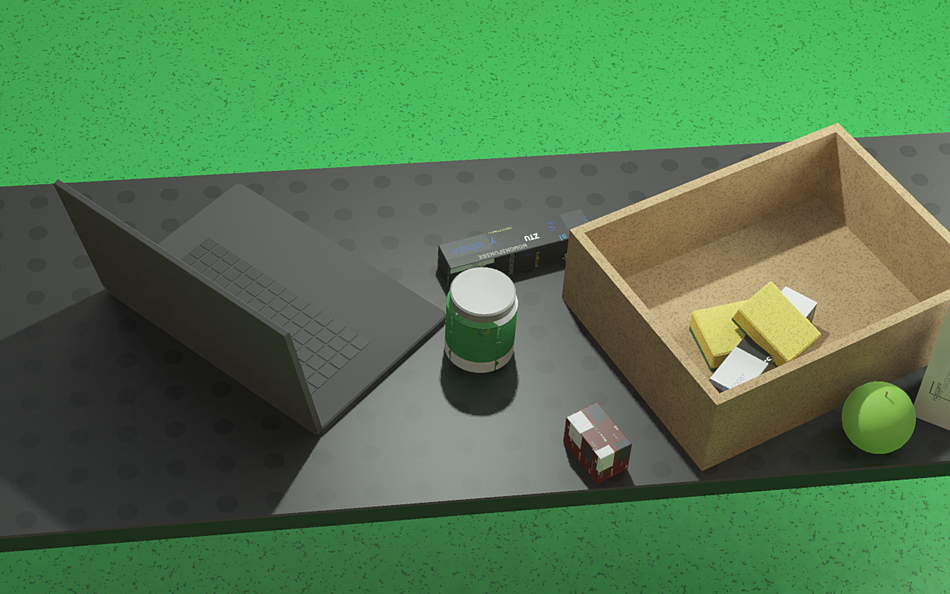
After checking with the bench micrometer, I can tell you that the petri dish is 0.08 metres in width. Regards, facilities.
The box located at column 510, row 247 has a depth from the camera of 2.24 metres.
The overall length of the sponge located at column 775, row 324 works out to 0.09 metres.
